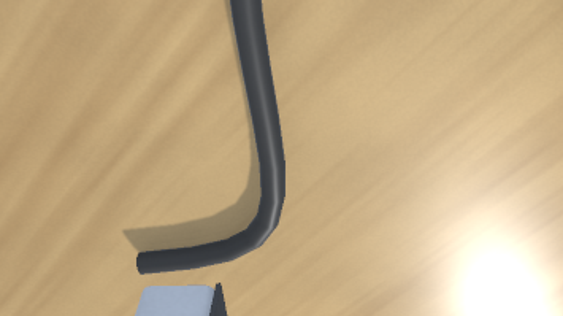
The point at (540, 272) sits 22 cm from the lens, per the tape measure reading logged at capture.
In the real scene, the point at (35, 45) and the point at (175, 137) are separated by 4 cm, point to point.
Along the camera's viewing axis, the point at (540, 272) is 22 cm out.
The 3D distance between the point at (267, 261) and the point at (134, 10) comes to 10 cm.
